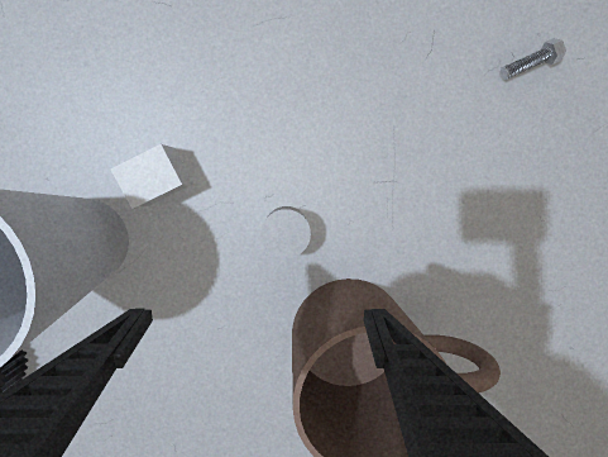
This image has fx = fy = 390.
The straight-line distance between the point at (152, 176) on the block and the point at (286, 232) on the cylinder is 81 mm.
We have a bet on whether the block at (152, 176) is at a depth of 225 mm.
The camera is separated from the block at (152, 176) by 218 mm.
